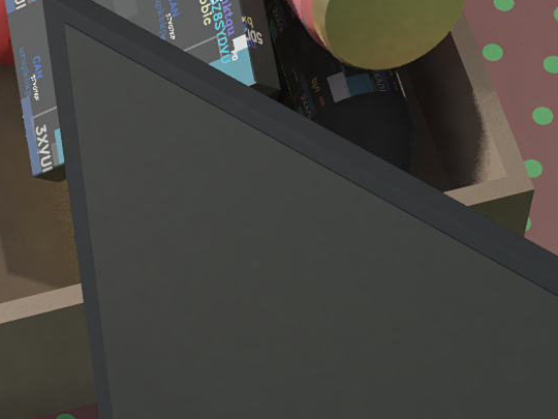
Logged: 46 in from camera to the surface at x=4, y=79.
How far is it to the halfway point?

23 in

